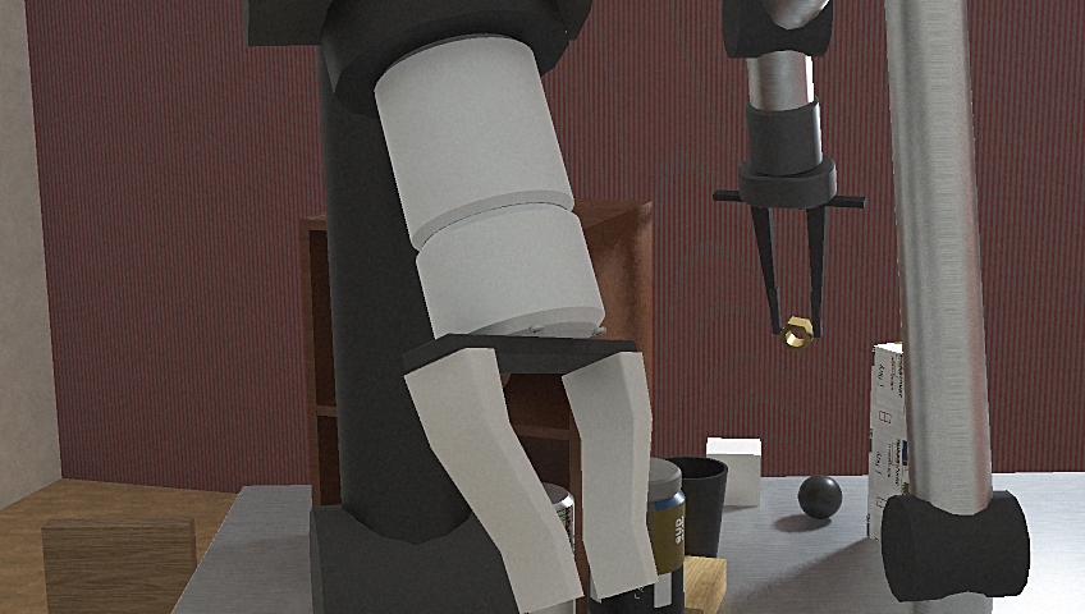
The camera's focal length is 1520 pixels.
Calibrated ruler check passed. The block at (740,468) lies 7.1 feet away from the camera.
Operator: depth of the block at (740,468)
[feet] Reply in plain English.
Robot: That's given as 7.1 feet.
